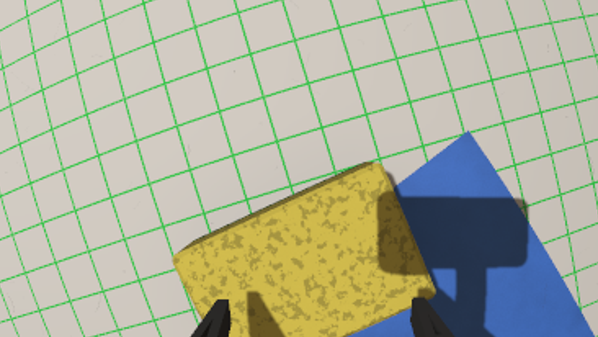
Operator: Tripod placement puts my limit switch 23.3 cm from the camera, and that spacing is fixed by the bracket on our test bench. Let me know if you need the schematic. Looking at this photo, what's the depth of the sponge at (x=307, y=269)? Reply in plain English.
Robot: I'd estimate 20.7 cm.
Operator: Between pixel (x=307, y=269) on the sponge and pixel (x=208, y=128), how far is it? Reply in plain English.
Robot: Straight line: 9 cm.
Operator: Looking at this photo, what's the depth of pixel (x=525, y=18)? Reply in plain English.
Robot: I'd estimate 24 cm.
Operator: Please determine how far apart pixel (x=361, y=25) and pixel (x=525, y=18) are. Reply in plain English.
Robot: The distance is about 9.1 cm.
